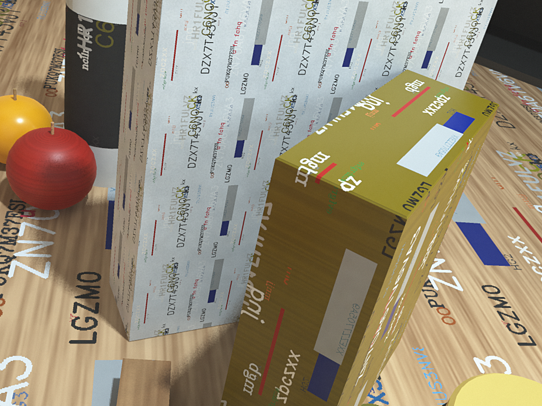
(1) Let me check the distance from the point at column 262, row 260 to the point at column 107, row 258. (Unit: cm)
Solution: Roughly 23.6 centimeters in a straight line.
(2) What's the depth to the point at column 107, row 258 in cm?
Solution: It's 48.8 centimeters away.
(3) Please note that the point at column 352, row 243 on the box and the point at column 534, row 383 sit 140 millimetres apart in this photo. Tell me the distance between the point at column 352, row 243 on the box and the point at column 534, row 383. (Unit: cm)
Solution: Using the given value, 14 centimeters.
